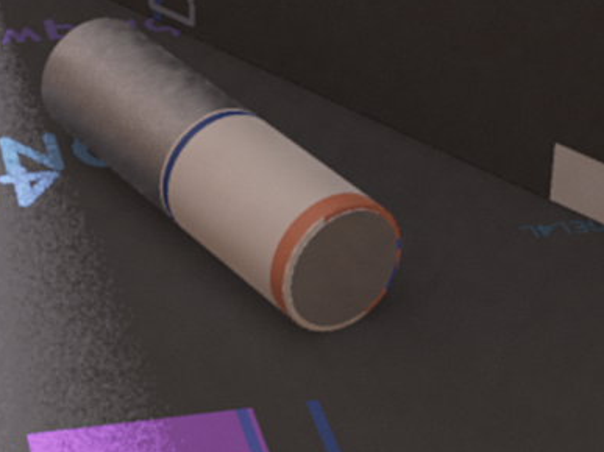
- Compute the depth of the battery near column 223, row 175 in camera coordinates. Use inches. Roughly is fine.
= 11
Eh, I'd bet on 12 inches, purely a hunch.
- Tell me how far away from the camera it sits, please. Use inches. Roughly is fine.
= 11
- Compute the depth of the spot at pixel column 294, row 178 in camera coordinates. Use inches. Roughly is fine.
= 11
